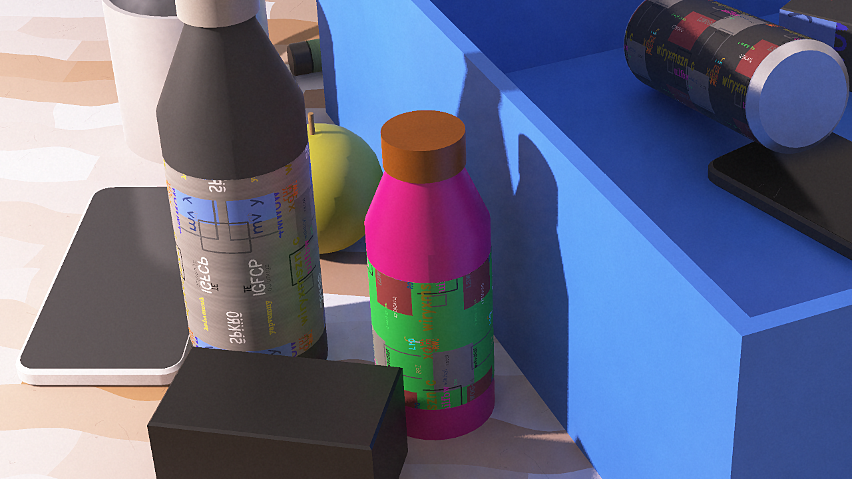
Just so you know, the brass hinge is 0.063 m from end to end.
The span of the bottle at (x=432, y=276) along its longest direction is 0.128 m.
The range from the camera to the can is 0.706 m.
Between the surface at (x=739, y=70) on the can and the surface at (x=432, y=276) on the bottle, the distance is 0.221 m.
